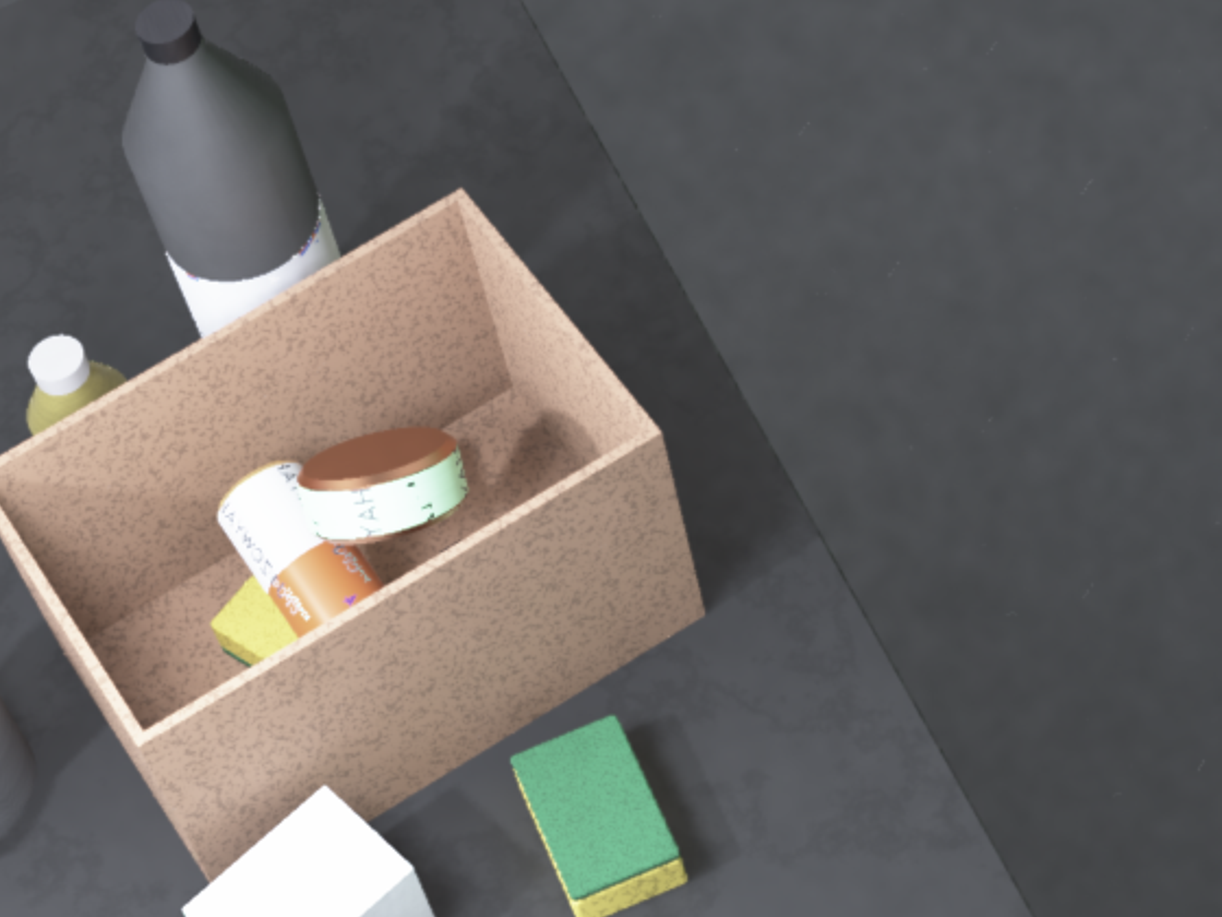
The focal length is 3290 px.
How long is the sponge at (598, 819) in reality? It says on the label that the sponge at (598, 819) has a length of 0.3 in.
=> 0.3 in can't be right. It looks like about 0.3 feet.
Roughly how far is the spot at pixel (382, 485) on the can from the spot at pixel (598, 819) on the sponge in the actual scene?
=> 0.7 feet
